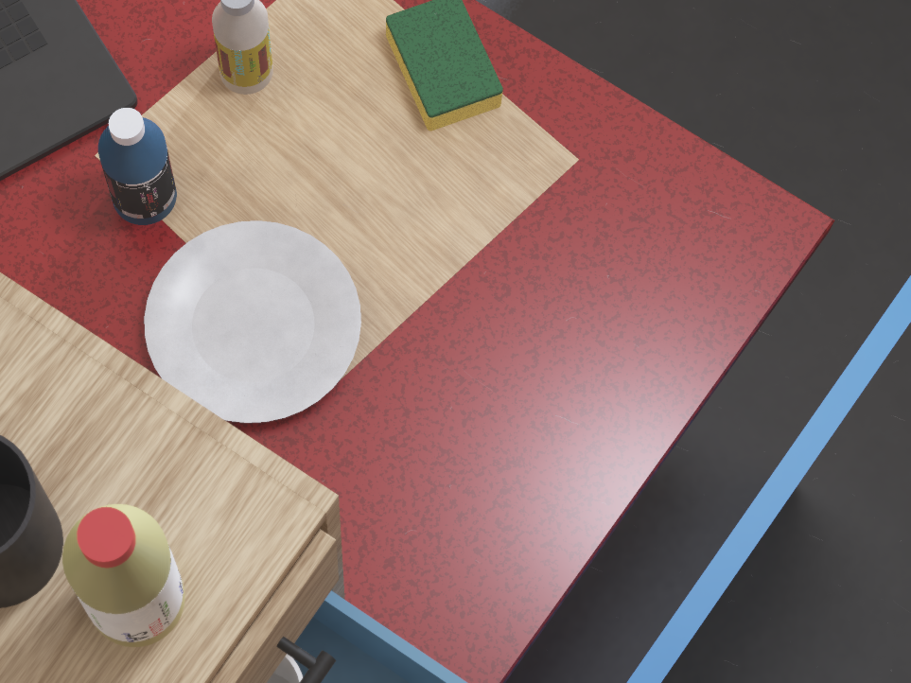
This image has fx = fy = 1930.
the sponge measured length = 12 centimetres
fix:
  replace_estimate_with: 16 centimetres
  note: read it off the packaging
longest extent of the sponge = 16 centimetres
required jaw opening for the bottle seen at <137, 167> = 8 centimetres
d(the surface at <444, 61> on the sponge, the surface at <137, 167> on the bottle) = 42 centimetres
